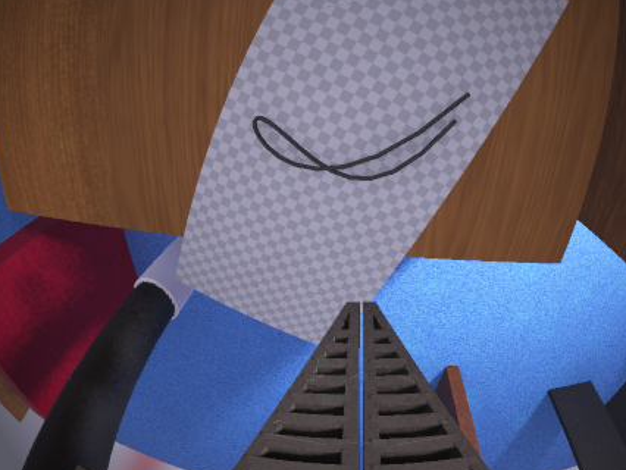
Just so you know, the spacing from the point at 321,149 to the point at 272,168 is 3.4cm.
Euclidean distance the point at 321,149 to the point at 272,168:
3.4cm
